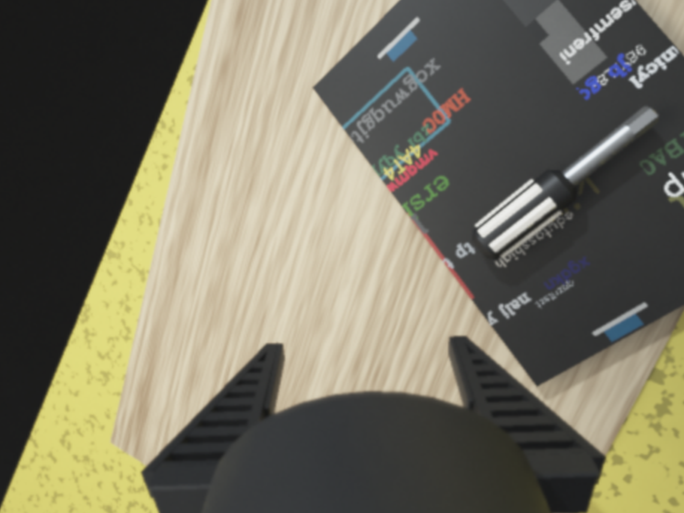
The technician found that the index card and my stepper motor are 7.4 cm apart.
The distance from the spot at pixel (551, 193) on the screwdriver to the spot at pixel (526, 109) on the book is 4.2 cm.
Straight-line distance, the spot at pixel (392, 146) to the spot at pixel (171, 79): 59.1 cm.
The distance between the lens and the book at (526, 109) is 19.8 cm.
